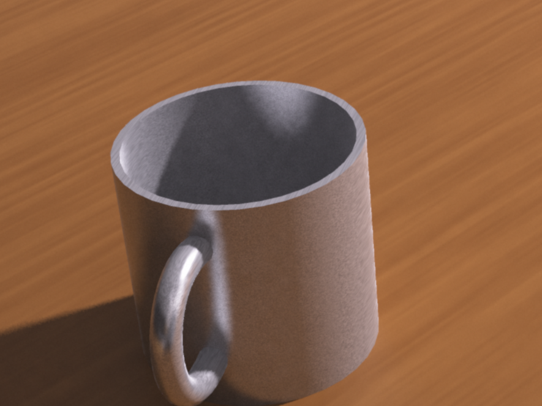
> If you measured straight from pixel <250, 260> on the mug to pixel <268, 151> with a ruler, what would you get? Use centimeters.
Straight line: 8 cm.
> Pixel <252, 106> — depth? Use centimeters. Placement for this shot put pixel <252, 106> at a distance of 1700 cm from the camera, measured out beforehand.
About 53.7 cm, going by the photo. Is 1700 cm a typo?
